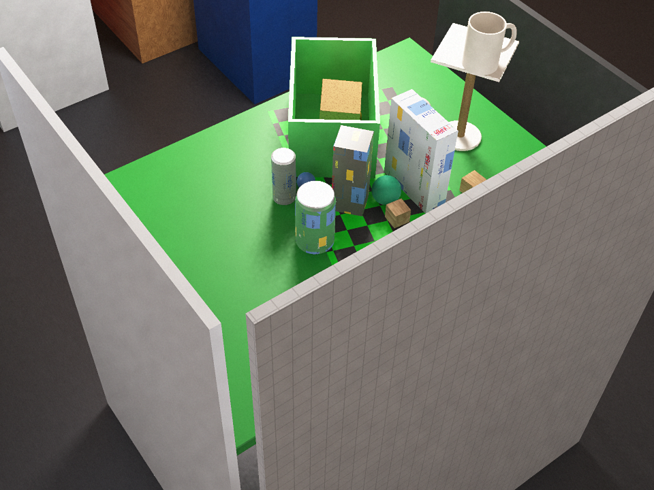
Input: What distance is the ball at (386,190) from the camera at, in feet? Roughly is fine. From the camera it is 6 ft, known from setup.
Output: 6 ft.
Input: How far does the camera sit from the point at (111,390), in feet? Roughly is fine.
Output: About 8 ft.
